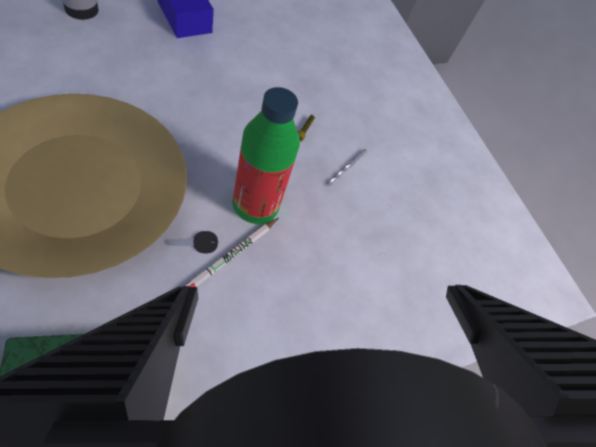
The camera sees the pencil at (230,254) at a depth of 48.2 cm.
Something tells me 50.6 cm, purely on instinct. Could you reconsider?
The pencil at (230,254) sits 48.2 cm from the camera.
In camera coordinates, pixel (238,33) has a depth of 66.9 cm.
